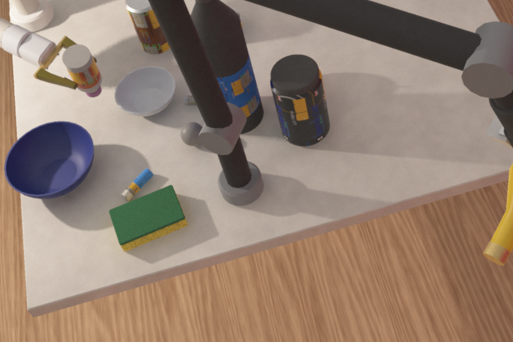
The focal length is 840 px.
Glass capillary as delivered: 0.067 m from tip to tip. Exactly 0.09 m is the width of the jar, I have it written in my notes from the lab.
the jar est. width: 0.09 m
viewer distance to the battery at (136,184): 1.57 m
